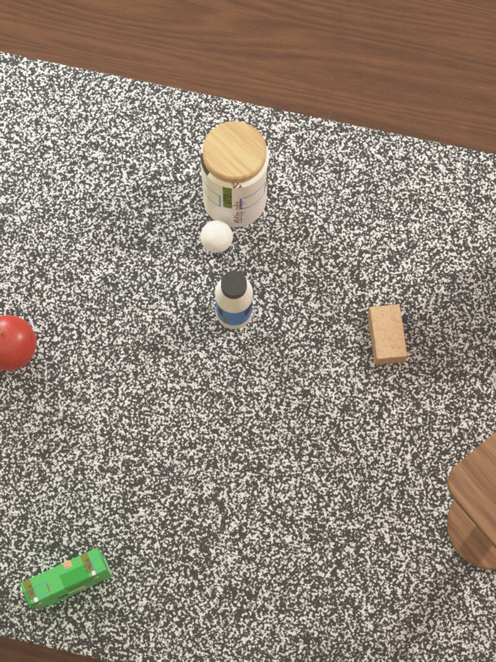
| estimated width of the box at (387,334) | 4 cm |
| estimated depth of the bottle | 129 cm |
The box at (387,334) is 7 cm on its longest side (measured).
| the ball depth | 137 cm |
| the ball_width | 4 cm |
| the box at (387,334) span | 7 cm |
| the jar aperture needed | 8 cm |
